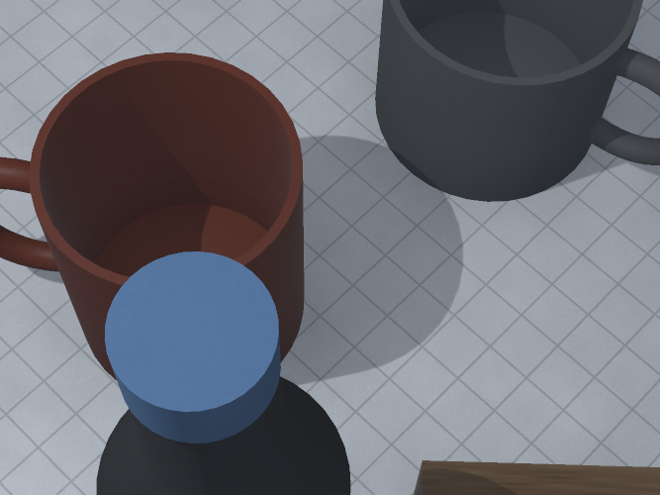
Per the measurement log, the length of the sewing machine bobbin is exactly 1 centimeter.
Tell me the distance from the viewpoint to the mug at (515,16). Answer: 53.8 centimeters
